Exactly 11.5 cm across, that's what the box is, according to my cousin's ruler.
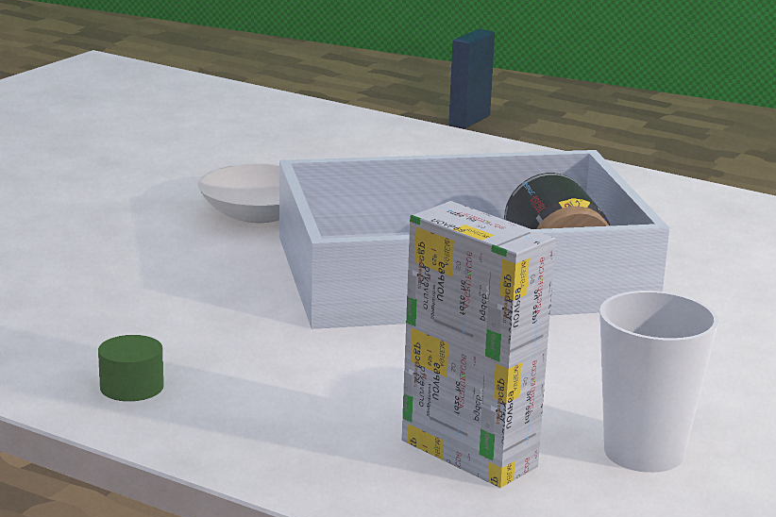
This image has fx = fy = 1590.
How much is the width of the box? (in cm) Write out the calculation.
Actual size ≈ 11.5 cm (from the question)
Answer: 11.5 cm
